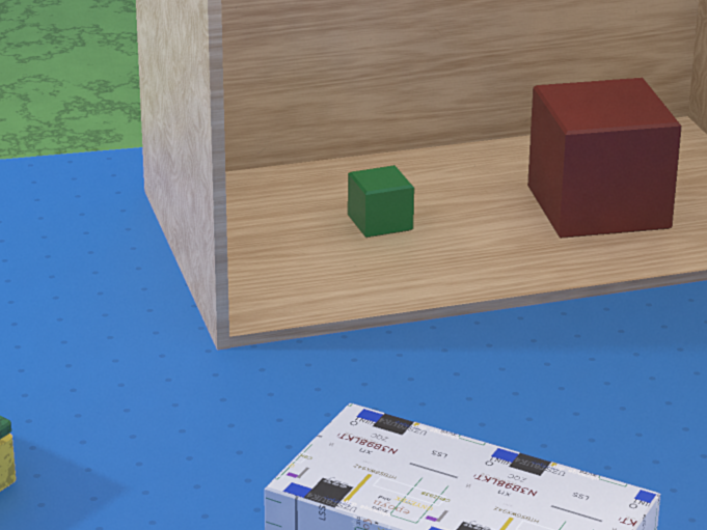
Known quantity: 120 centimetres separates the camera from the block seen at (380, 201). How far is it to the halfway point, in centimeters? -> 60
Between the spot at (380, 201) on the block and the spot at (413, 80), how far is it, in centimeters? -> 12.6
